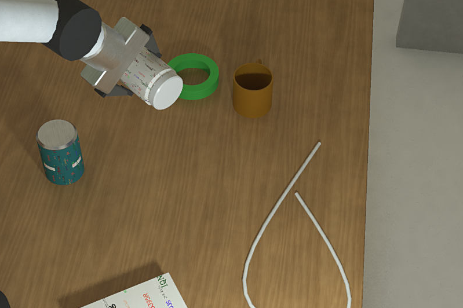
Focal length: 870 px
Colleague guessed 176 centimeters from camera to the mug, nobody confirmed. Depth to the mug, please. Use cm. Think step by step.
Actual size ≈ 11.0 cm
Edge pixels: (253, 62), (253, 117)
Size in pixels = 117 − 62 = 55 px
Depth = focal length × actual size / size in pixels = 870 × 11.0 / 55 = 174.0 cm
